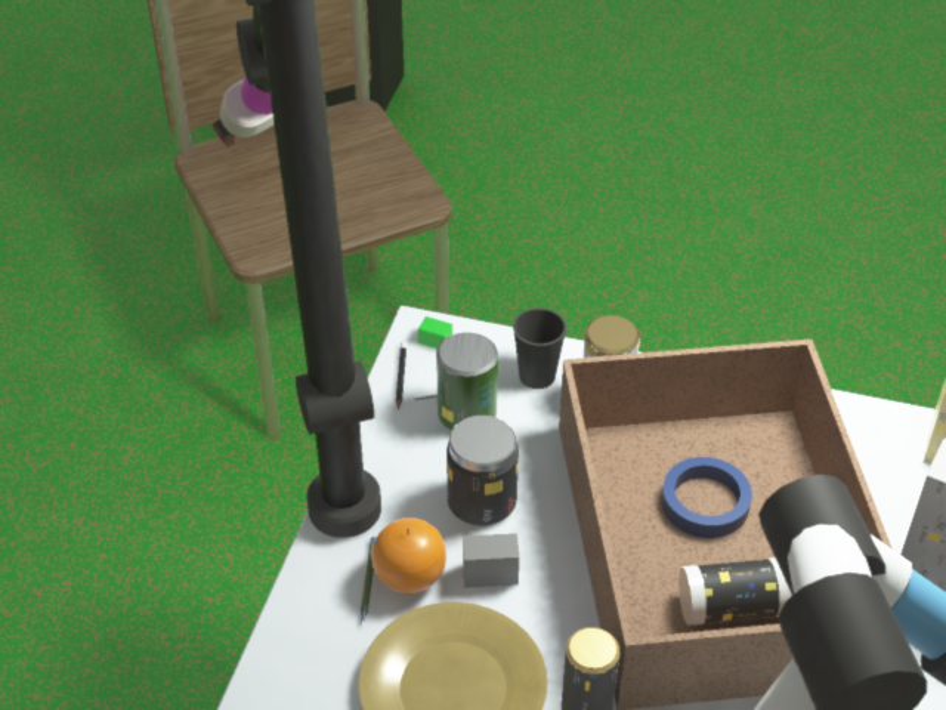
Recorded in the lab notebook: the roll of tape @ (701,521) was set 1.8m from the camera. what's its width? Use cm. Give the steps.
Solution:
Depth ≈ 180.0 cm (as stated)
Endpoints: (662, 488), (749, 506)
Size in pixels = √((749 - 662)² + (506 - 488)²) = 89 px
Focal length ≈ 1510 px
Physical size = depth · size in pixels / focal length = 180.0 · 89 / 1510 = 10.6 cm
